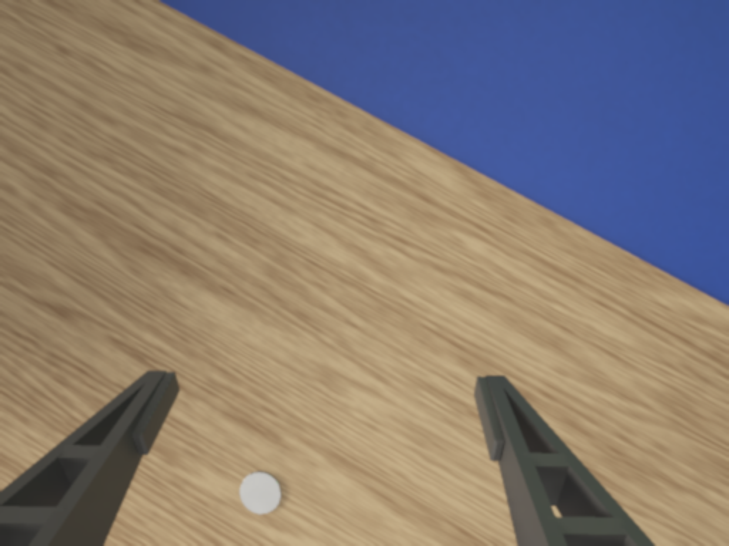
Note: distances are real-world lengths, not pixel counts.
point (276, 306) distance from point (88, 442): 5.2 inches
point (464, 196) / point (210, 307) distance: 5.1 inches
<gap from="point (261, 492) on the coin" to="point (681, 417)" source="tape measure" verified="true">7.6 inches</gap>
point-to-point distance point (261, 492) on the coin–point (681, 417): 7.6 inches
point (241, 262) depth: 8.8 inches
